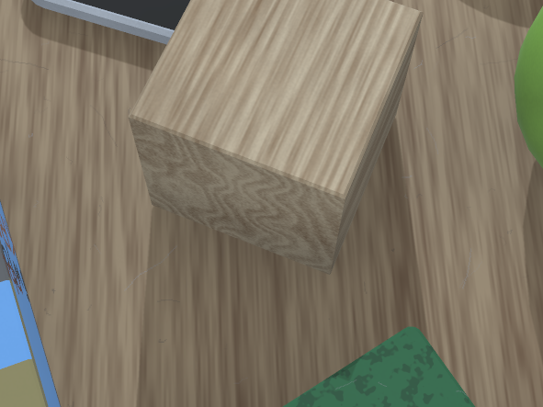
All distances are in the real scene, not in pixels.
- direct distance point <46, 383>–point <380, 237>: 10 cm
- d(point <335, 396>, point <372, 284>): 6 cm
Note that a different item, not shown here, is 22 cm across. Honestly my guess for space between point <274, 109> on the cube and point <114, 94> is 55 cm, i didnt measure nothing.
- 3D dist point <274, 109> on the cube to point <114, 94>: 8 cm
